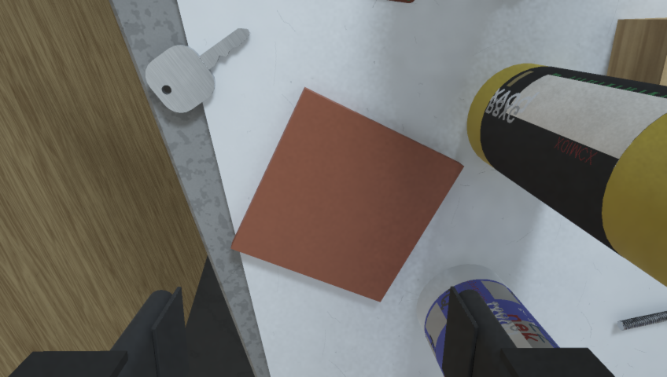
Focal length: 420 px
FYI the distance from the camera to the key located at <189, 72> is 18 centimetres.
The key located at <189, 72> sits 18 centimetres from the camera.
